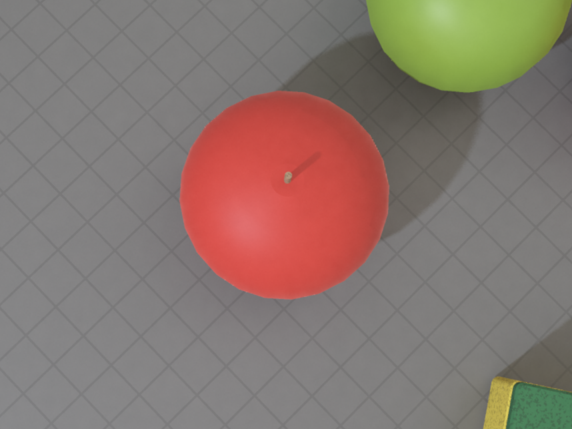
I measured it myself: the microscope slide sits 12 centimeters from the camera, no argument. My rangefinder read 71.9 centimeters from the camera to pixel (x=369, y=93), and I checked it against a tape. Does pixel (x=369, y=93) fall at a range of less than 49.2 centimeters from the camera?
nope

